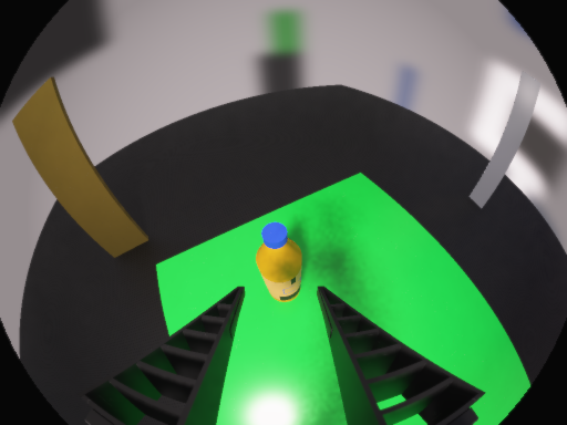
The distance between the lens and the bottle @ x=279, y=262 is 23.2cm.
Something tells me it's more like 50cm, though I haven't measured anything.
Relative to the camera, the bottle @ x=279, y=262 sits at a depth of 23.2cm.
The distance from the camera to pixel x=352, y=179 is 57.5cm.
